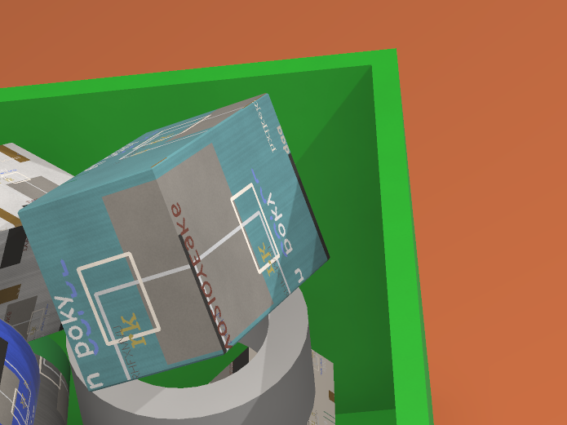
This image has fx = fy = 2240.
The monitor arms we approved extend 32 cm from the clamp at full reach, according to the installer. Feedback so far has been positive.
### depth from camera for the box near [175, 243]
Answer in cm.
About 90.5 cm.

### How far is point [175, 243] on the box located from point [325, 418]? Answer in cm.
About 21.2 cm.

